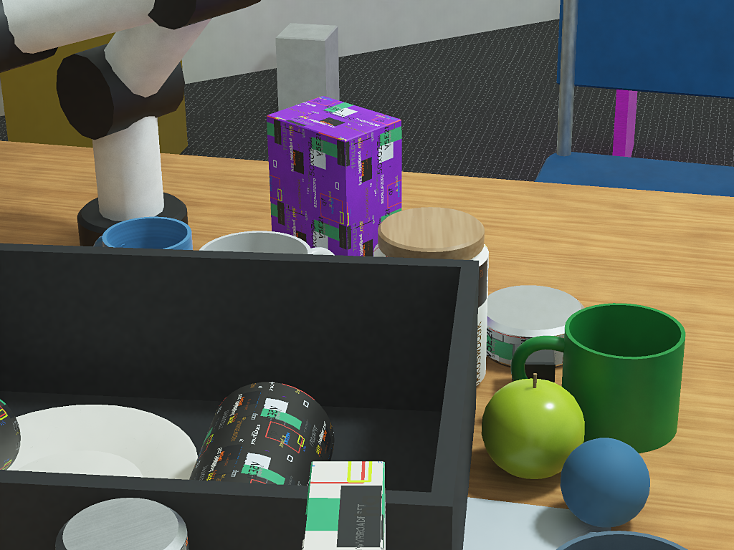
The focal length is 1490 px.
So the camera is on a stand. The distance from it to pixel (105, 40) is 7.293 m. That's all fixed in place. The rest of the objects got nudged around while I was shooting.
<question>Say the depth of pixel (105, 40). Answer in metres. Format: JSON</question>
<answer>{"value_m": 7.293}</answer>
